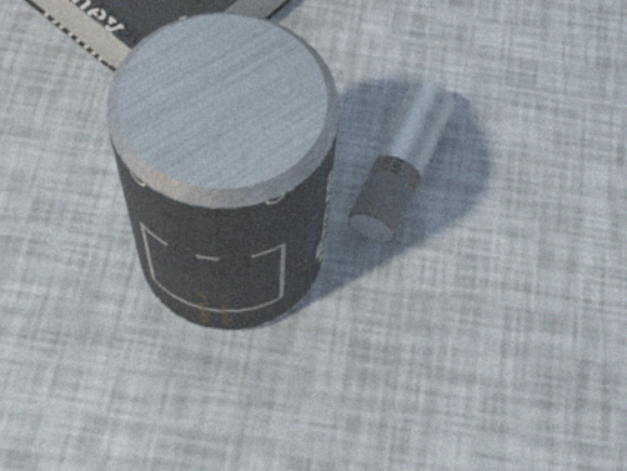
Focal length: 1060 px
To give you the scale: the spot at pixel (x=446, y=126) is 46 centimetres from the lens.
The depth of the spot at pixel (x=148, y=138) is 32.4 centimetres.
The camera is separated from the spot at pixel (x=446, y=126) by 46 centimetres.
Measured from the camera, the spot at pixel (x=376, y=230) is 42.4 centimetres away.
